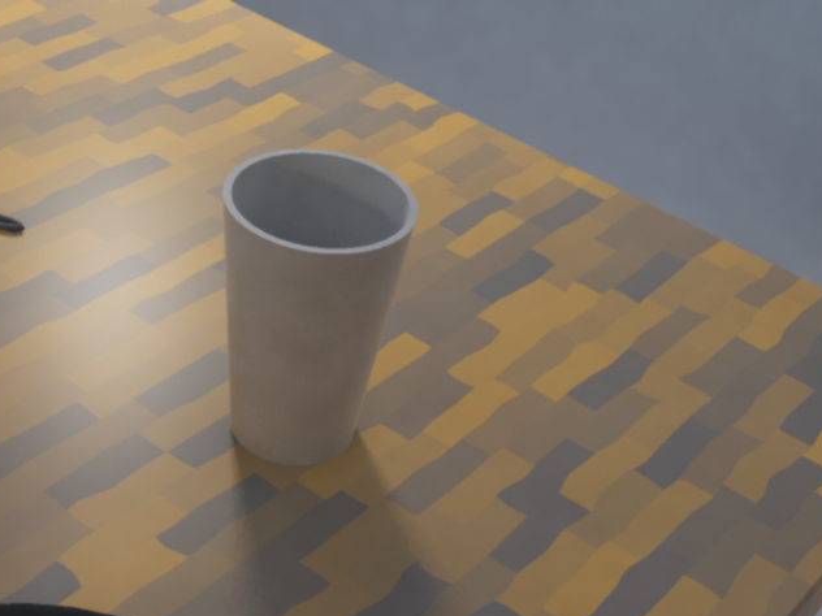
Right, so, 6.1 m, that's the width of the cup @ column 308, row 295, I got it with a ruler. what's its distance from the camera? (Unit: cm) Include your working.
6.1 m can't be right, so I'll go by the picture.
Physical size ≈ 6.1 cm
Edges: (226, 307), (389, 307)
Size in the image = 389 - 226 = 163 px
Focal length ≈ 1550 px
Distance from the camera = focal length × physical size / size in the image = 1550 × 6.1 / 163 = 58.0 cm
